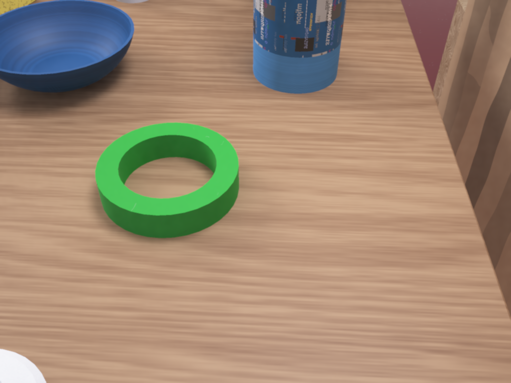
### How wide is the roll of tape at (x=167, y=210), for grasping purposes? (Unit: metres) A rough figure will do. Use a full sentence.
The width across the roll of tape at (x=167, y=210) works out to 0.11 m.

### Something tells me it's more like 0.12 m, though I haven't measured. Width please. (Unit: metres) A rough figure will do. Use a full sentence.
For the roll of tape at (x=167, y=210), the width is 0.11 m.

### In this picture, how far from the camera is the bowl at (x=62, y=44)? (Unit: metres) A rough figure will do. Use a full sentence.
The distance between the lens and the bowl at (x=62, y=44) is 0.6 m.

